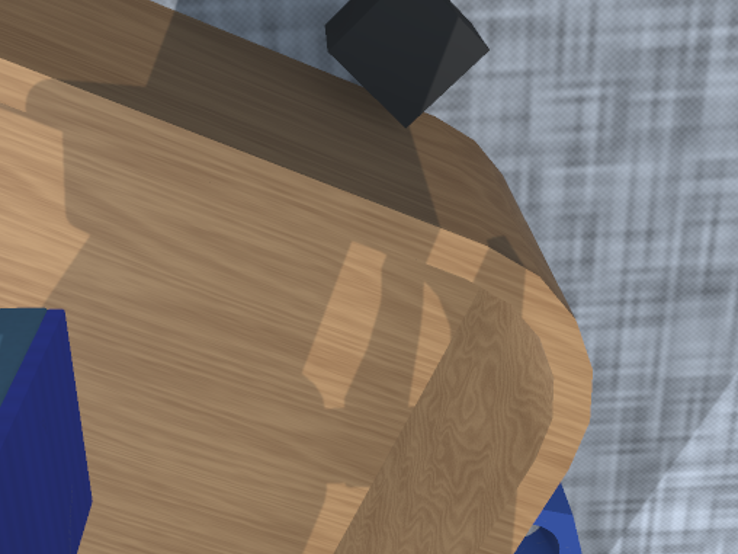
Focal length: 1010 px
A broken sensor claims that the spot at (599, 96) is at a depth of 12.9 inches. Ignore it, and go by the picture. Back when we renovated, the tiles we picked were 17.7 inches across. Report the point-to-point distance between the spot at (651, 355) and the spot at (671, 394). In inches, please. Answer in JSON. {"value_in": 0.6}
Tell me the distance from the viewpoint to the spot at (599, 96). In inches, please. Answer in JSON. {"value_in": 10}
